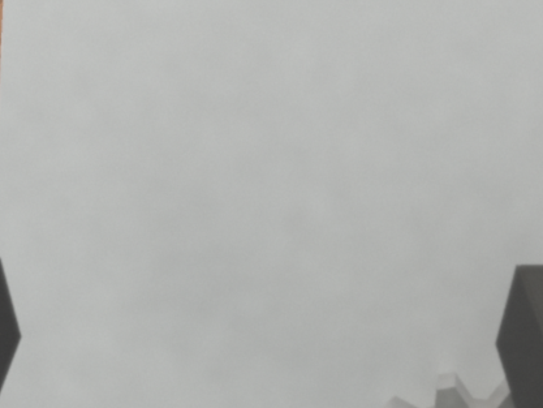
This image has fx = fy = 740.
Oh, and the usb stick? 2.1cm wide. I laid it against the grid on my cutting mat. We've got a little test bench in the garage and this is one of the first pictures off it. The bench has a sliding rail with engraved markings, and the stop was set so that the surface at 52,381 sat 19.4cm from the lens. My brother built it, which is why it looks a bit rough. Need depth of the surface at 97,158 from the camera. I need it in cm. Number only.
18.9
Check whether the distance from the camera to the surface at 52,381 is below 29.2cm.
Yes
